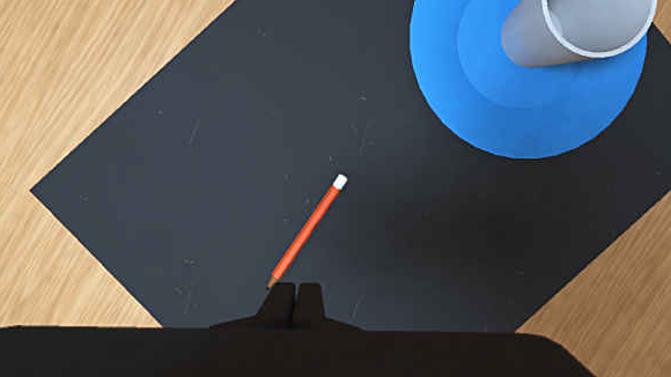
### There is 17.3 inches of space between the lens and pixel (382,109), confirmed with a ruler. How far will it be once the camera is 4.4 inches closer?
12.9 inches

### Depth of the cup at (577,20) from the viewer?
around 16.3 inches

